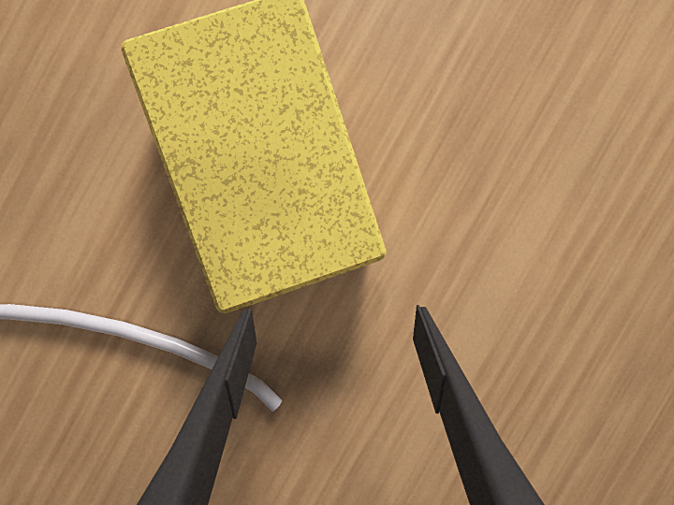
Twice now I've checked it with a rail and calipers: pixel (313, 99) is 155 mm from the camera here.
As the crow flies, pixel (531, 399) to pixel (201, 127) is 239 mm.
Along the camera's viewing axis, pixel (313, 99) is 155 mm out.
